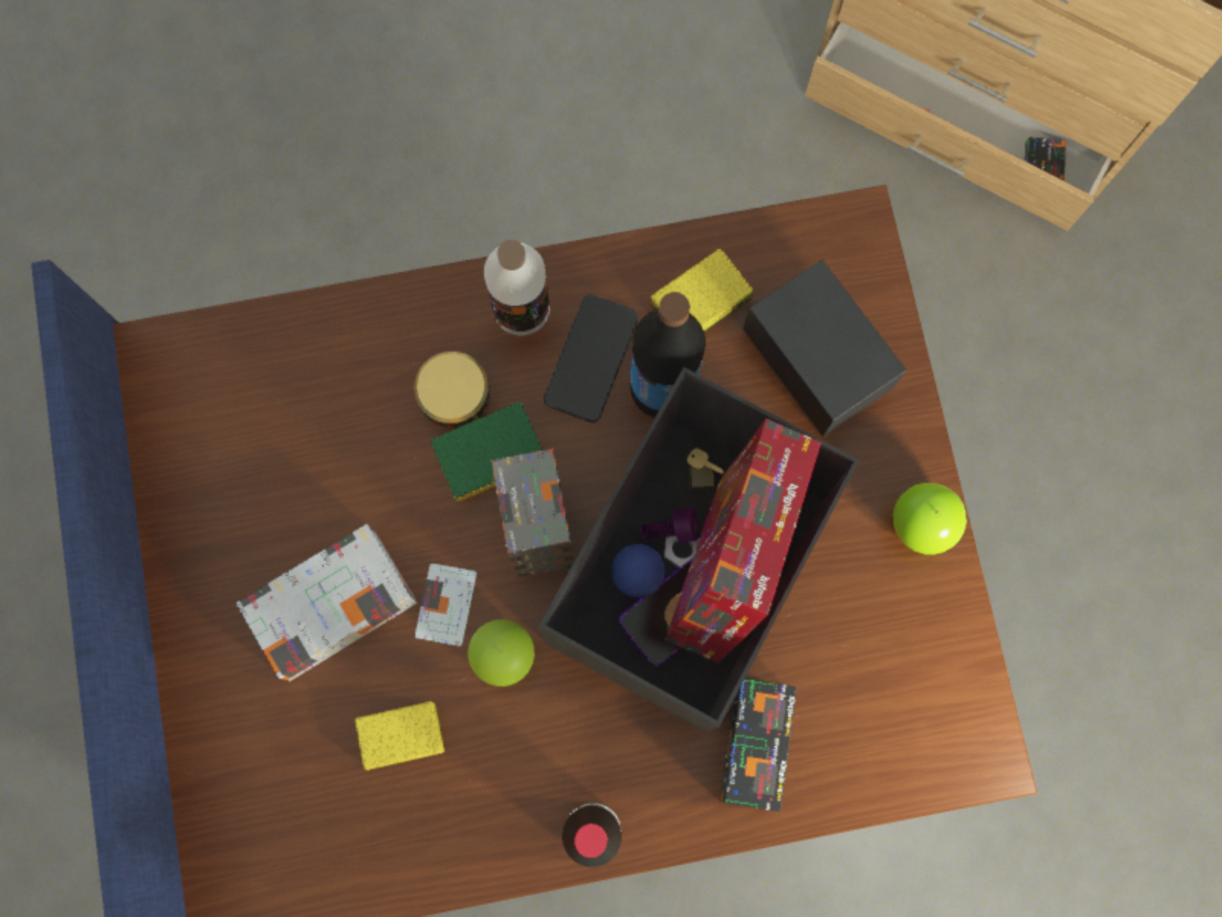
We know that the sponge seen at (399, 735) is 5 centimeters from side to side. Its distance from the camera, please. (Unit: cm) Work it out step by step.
Physical size = 5.0 cm (as stated)
Edge pixels: (393, 709), (405, 760)
Apparent size = √((405 - 393)² + (760 - 709)²) = 52 px
Focal length ≈ 1420 px
Depth = focal length × physical size / apparent size = 1420 × 5.0 / 52 = 136.5 cm
